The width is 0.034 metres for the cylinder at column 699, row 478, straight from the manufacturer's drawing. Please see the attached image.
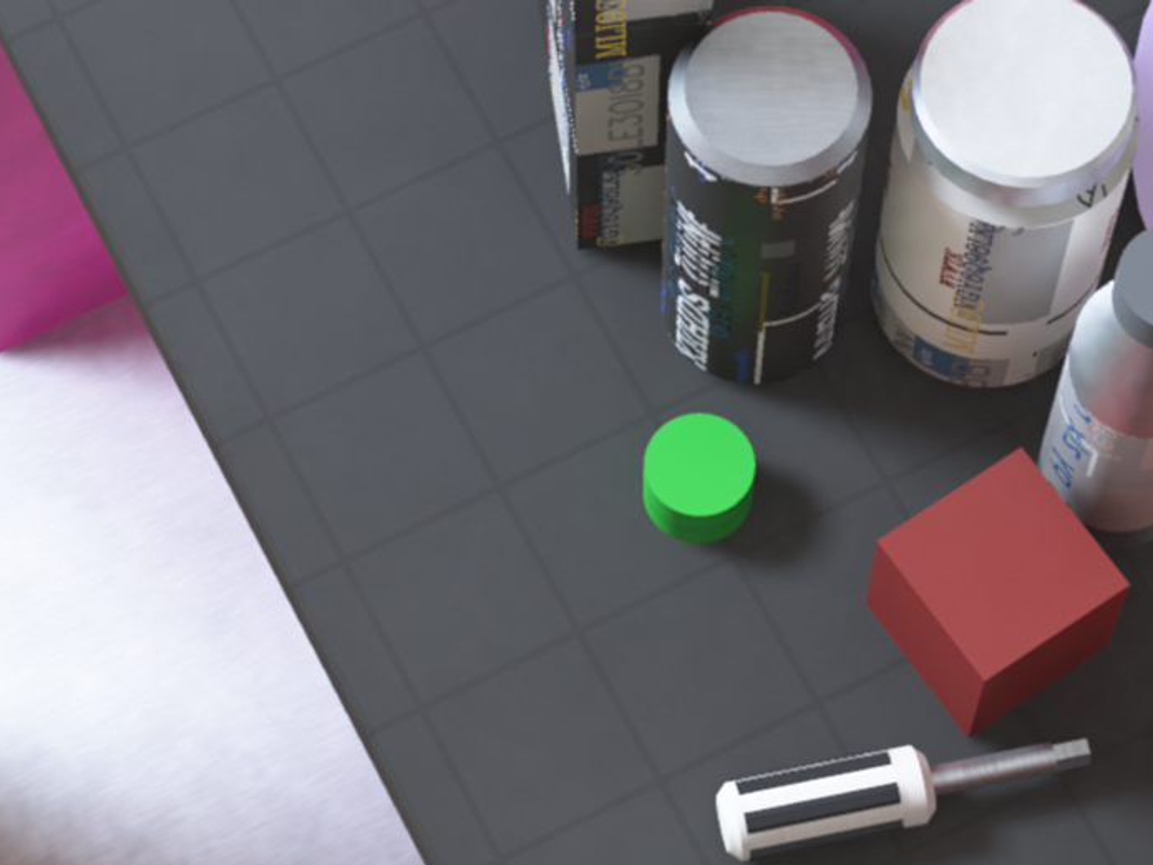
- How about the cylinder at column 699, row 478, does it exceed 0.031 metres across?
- yes
